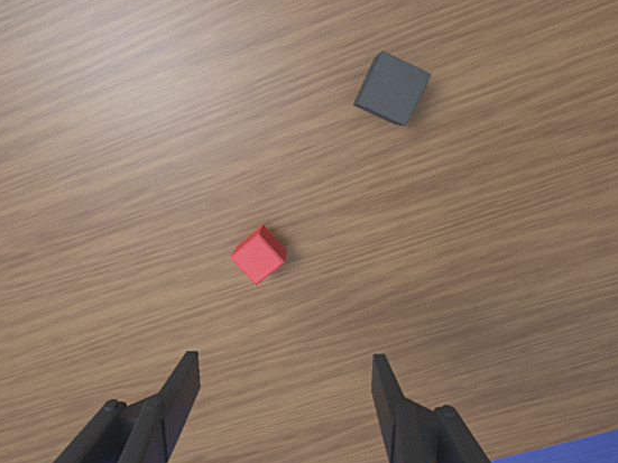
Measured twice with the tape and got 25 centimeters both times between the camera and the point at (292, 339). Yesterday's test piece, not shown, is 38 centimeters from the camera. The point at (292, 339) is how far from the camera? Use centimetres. 25 centimeters.
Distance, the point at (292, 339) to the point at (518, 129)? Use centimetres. About 18.1 centimeters.
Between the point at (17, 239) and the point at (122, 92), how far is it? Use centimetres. About 11.4 centimeters.
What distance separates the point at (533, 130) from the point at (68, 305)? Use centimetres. About 29.5 centimeters.
